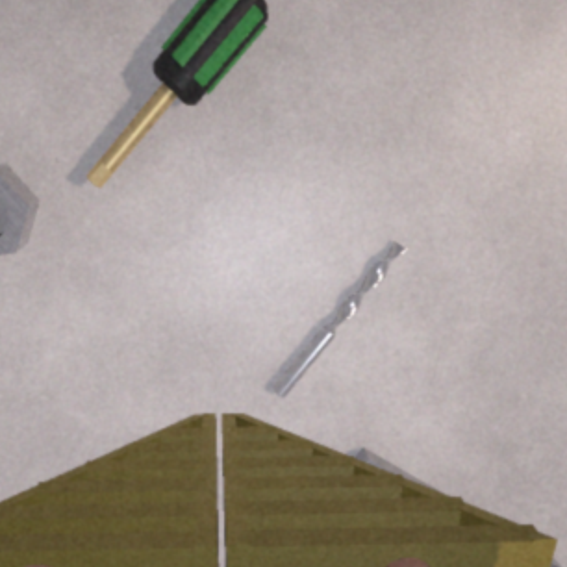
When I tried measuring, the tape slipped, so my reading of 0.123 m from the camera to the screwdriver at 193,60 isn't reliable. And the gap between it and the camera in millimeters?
227 millimetres

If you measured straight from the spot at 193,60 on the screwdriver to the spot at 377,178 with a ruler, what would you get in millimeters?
106 millimetres

